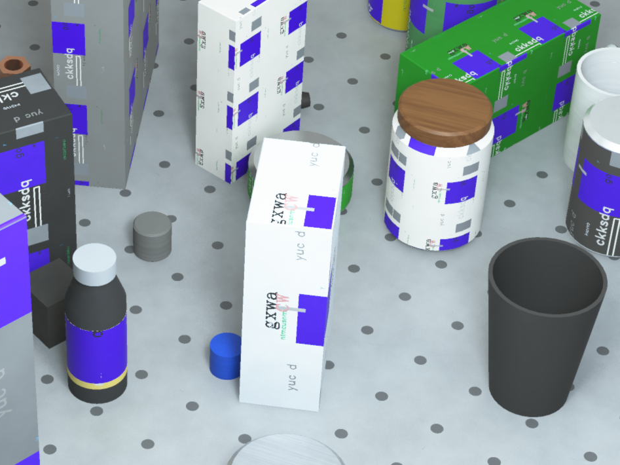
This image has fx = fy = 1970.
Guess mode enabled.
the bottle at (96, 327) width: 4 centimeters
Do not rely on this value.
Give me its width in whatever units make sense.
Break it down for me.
Depth ≈ 137.8 cm
Endpoints: (65, 323), (126, 323)
Size in the image = 126 - 65 = 61 px
Actual size = depth · size in the image / focal length = 137.8 · 61 / 1970 = 4.3 cm
